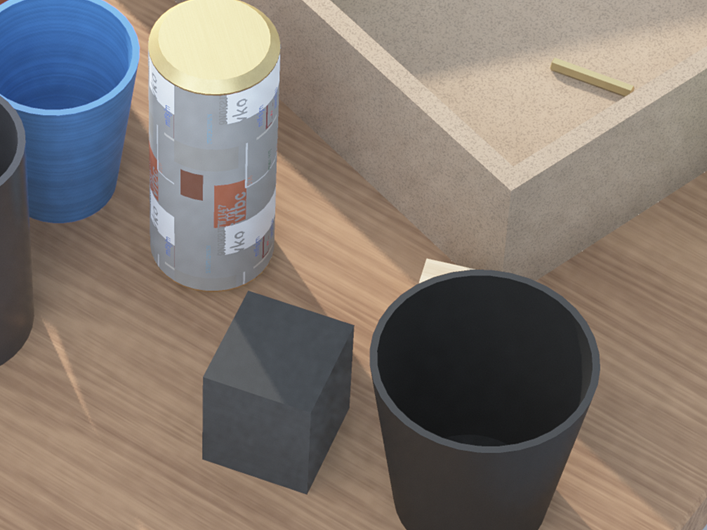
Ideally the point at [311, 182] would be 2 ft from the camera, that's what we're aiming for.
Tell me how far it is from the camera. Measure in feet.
Roughly 5.3 ft
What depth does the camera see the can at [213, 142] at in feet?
Roughly 4.9 ft
